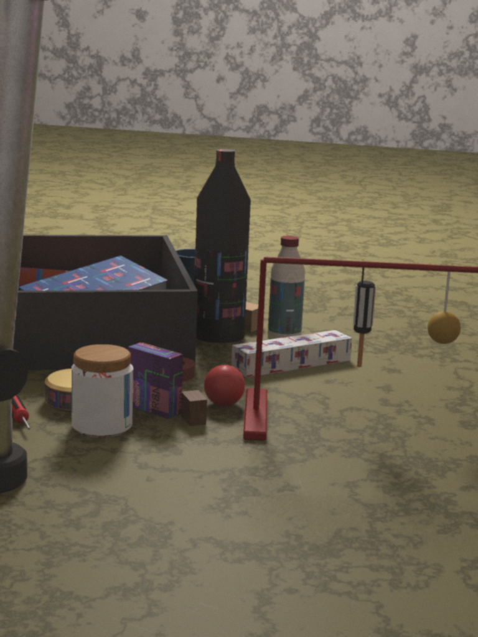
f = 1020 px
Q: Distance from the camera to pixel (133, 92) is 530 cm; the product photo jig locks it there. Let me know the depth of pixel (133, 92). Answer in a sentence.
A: I'll go with the given 530 cm.
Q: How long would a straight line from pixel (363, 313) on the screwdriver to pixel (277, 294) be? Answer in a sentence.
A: It comes to 42.5 cm.
